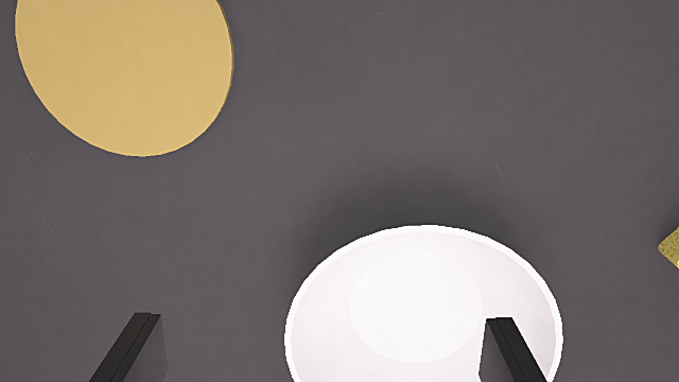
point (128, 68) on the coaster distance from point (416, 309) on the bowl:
189 mm
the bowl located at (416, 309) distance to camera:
275 mm
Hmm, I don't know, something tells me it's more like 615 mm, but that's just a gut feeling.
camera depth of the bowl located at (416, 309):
275 mm
